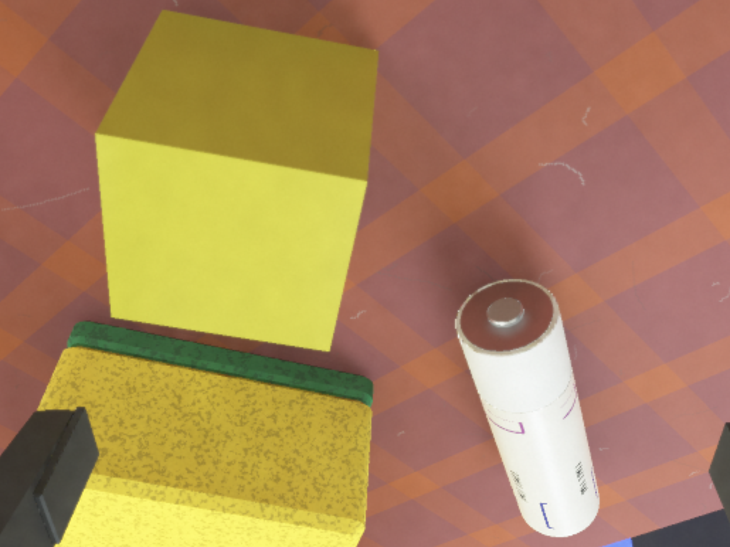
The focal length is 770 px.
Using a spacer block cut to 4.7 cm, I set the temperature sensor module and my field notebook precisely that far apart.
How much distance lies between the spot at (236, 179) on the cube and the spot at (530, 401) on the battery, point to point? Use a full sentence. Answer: In the real scene, the spot at (236, 179) on the cube and the spot at (530, 401) on the battery are separated by 7.4 cm, point to point.
